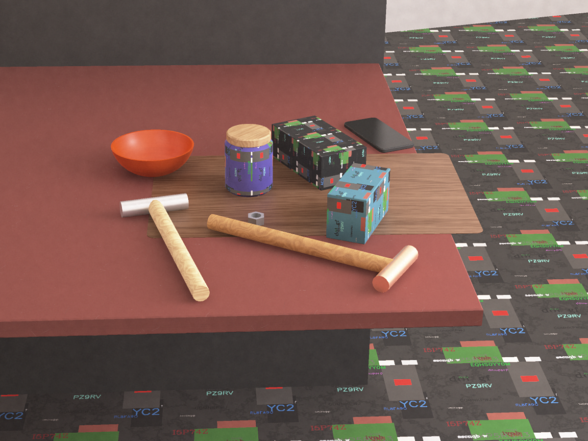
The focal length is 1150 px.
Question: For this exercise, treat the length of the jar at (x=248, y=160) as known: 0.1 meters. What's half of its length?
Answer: 0.05 meters.

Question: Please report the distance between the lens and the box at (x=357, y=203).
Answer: 1.43 meters.

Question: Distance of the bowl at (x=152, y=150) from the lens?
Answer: 1.68 meters.

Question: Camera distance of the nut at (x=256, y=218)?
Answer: 1.48 meters.

